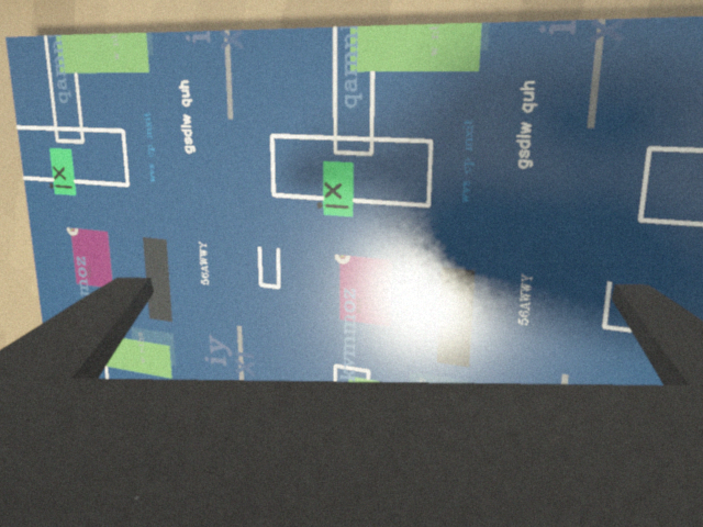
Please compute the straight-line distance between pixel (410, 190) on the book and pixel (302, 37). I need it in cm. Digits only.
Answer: 5.5
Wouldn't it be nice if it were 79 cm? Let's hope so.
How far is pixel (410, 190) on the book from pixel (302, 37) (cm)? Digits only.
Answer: 5.5
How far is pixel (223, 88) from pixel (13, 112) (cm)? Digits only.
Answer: 10.6
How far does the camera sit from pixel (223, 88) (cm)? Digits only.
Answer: 18.4
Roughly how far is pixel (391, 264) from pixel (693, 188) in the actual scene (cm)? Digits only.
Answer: 8.4
